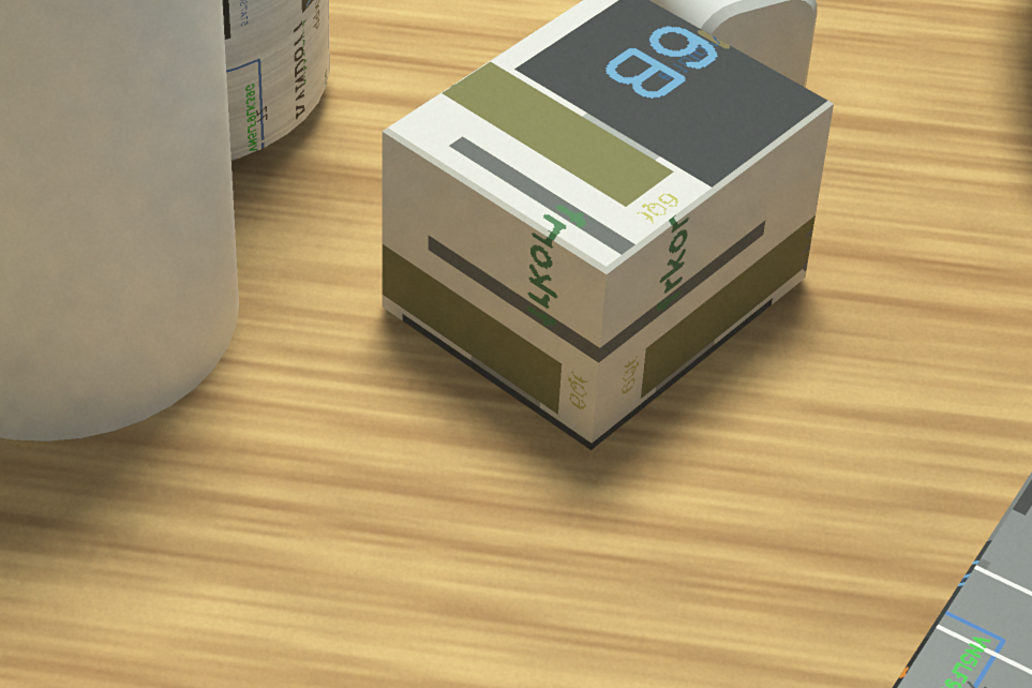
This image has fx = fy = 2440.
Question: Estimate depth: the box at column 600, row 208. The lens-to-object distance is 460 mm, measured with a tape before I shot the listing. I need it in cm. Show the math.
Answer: Distance from the camera ≈ 46.0 cm (as stated)
So the depth is 46.0 cm.
